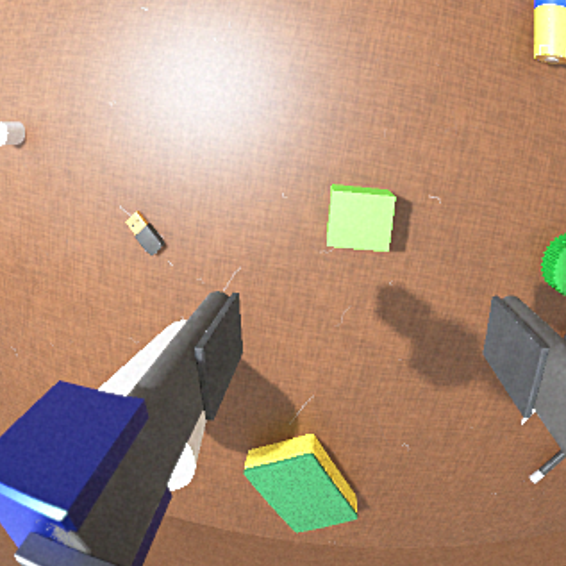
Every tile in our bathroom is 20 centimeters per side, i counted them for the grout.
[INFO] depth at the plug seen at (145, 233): 26.7 centimeters
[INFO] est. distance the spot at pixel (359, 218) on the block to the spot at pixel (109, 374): 25 centimeters
